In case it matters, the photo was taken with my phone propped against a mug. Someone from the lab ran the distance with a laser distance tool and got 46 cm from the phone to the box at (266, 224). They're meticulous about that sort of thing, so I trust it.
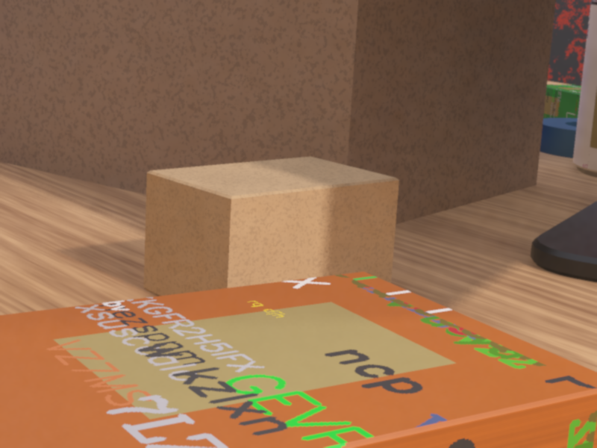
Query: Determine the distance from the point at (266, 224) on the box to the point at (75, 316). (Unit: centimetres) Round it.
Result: 15 cm
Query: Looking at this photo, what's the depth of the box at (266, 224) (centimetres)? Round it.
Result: No need to estimate: it's 46 cm.
